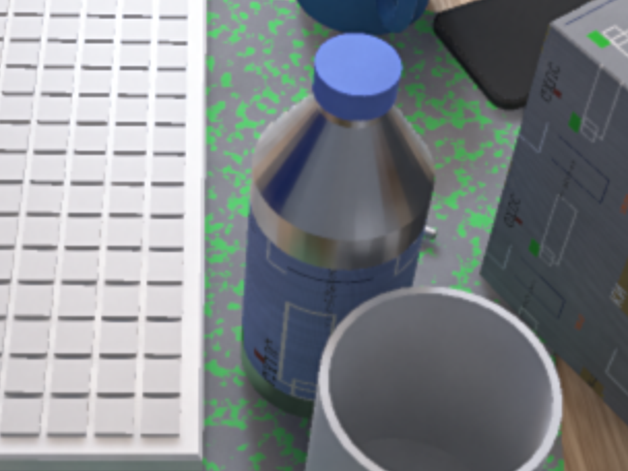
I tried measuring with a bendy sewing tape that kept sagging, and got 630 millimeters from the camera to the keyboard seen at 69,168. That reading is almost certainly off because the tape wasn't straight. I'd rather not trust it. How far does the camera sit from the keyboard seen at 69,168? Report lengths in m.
0.649 metres
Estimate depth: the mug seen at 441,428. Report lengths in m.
0.573 metres
